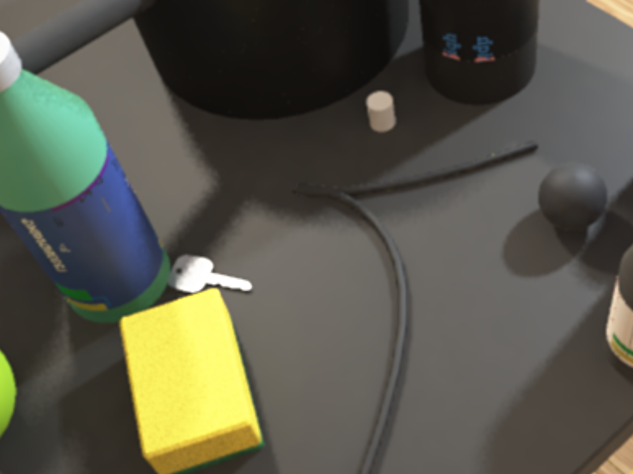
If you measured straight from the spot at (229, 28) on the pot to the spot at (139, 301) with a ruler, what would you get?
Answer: 17.4cm
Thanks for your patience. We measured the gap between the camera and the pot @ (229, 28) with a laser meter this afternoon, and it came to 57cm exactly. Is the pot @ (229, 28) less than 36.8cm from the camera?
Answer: no
